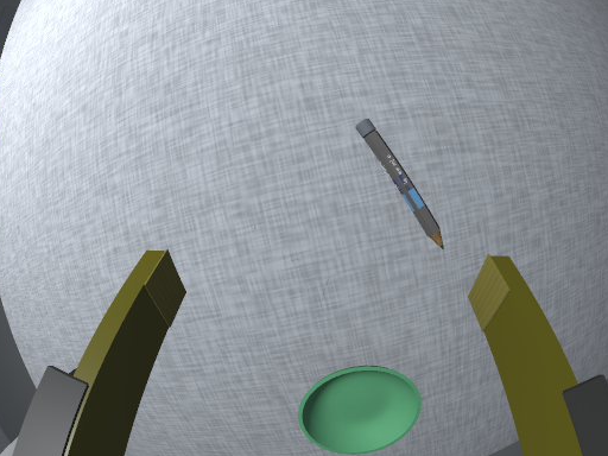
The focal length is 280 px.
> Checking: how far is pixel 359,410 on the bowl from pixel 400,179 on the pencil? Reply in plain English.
Estimated: 17.3 centimeters.
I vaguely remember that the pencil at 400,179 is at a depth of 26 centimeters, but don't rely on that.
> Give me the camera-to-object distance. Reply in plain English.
Roughly 16.1 centimeters from the viewpoint.
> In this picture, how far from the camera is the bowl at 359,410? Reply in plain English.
Maybe 17.8 centimeters.
